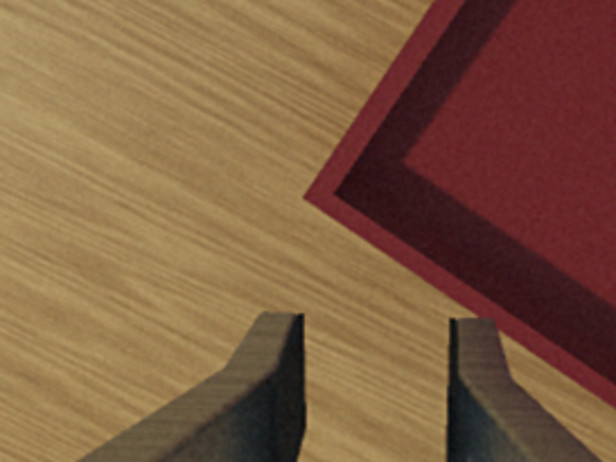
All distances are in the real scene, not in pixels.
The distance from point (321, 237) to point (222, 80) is 5.4 cm.
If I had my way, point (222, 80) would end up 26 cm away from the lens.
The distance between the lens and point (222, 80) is 27.1 cm.
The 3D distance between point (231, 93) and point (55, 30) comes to 5.3 cm.
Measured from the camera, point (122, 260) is 30.5 cm away.
